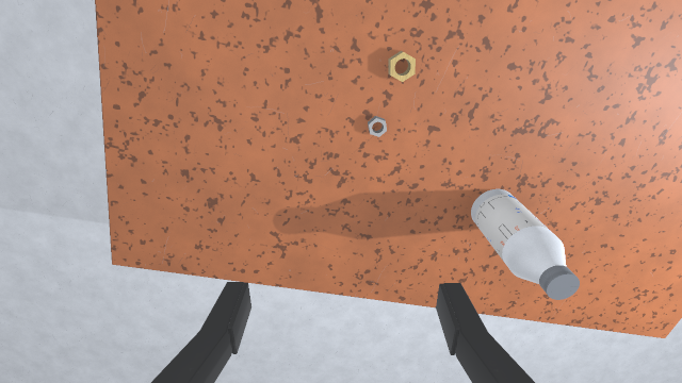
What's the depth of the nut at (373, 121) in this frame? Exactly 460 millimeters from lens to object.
460 millimeters

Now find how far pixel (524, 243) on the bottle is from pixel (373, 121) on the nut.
230 millimeters

